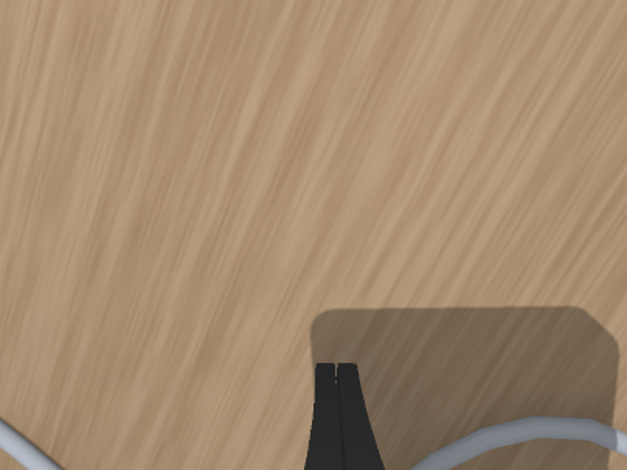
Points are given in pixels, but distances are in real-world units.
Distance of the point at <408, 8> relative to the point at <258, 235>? Roughly 6.2 centimetres in a straight line.
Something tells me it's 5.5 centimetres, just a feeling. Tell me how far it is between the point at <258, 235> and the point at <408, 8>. Looks like 6.2 centimetres.
